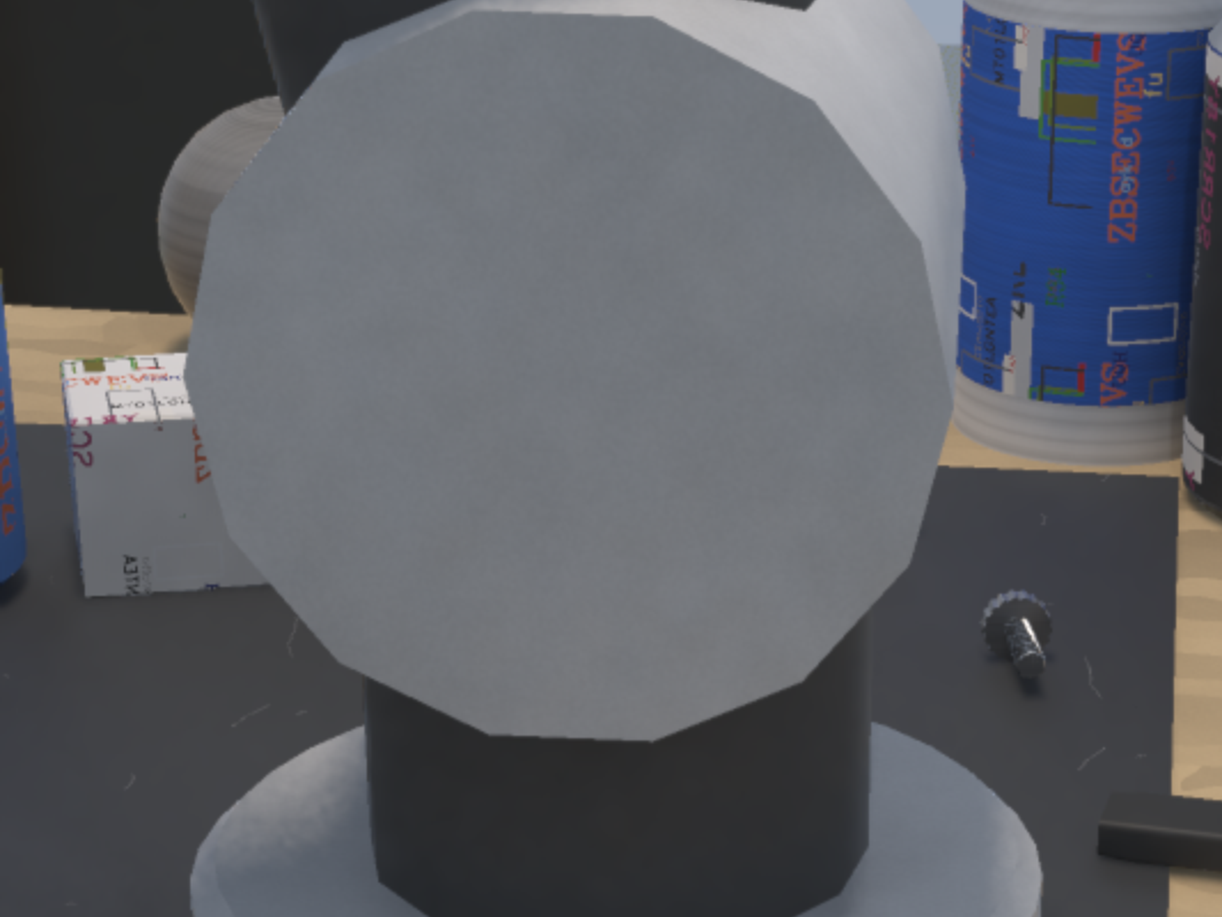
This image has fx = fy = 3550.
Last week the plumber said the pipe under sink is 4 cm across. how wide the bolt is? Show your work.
Distance ≈ 73.2 cm
Edges: (983, 627), (1048, 639)
Size in pixels = √((1048 - 983)² + (639 - 627)²) = 66 px
Physical size = distance · size in pixels / focal length = 73.2 · 66 / 3550 = 1.4 cm
